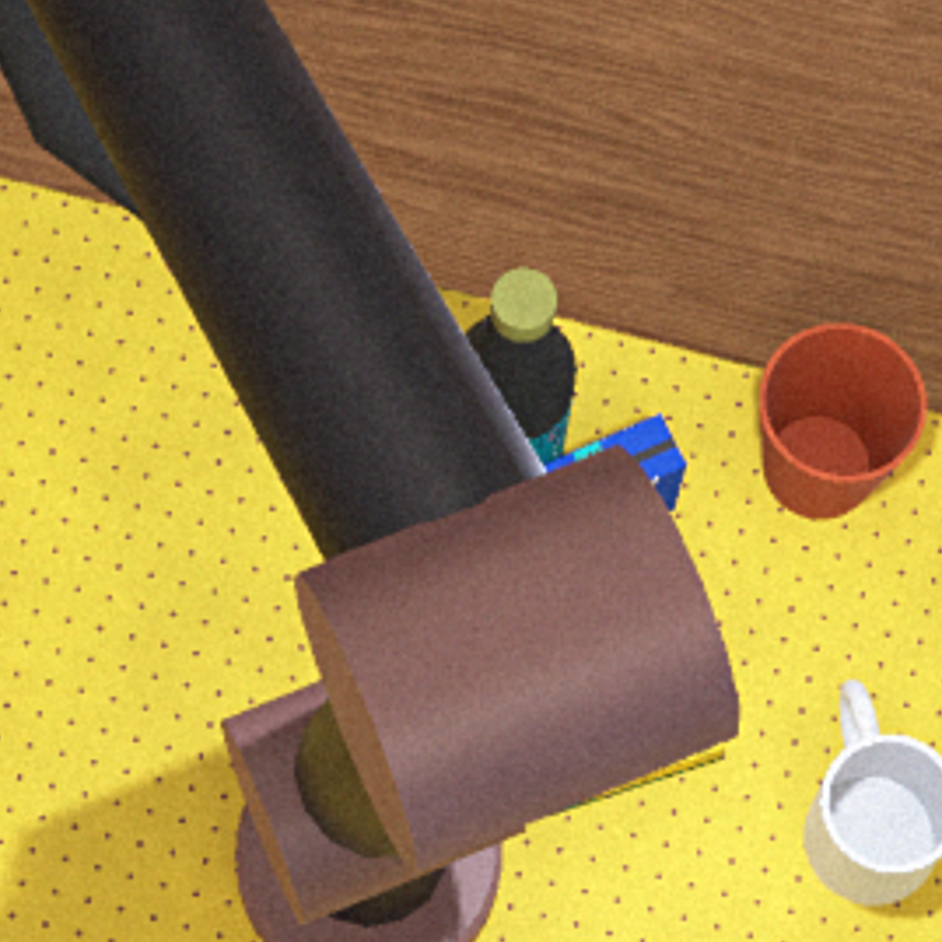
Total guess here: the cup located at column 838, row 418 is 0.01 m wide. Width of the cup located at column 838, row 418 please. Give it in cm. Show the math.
Depth: about 186.9 cm
Opposite edges: (765, 479), (896, 347)
Size in pixels = sqrt((896 - 765)^2 + (479 - 347)^2) = 186 px
Focal length: about 3730 px
Real size = depth * size in pixels / focal length = 186.9 * 186 / 3730 = 9.3 cm
